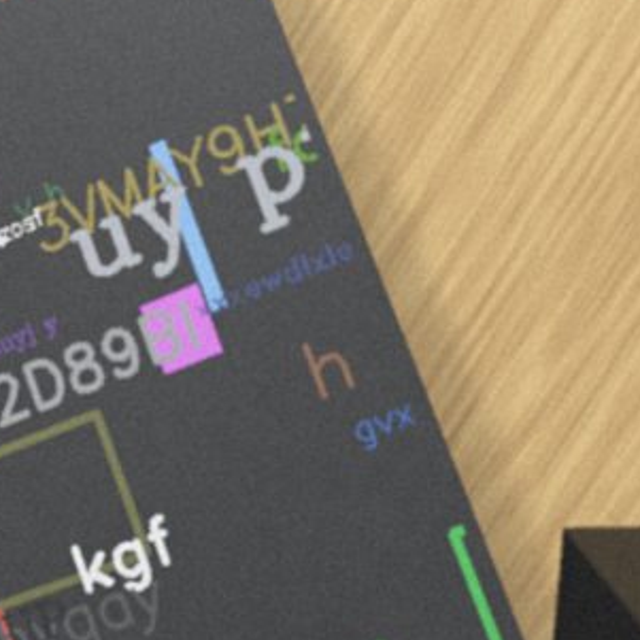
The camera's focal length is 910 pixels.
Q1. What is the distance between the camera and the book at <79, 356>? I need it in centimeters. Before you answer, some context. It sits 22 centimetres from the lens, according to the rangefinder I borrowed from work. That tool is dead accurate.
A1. 22 centimetres

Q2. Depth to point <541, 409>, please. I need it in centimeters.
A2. 25 centimetres

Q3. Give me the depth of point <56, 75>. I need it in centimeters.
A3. 22.4 centimetres

